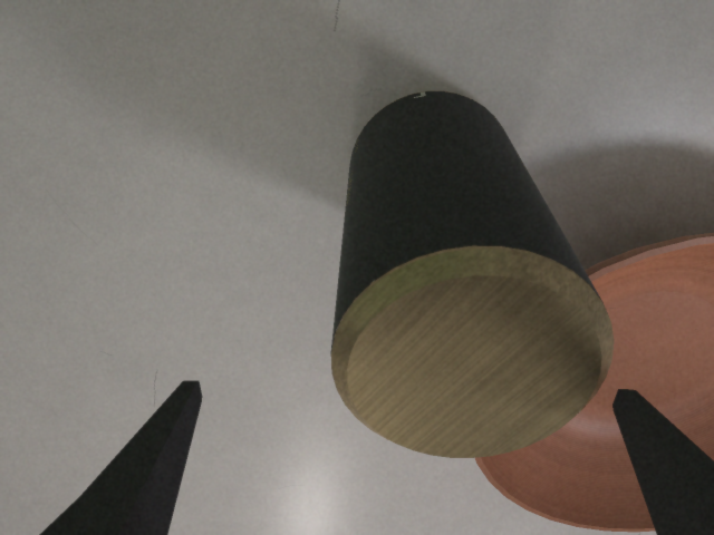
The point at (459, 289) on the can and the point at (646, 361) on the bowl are 0.214m apart.
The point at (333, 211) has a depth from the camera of 0.241m.
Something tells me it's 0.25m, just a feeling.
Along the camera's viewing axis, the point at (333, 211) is 0.241m out.
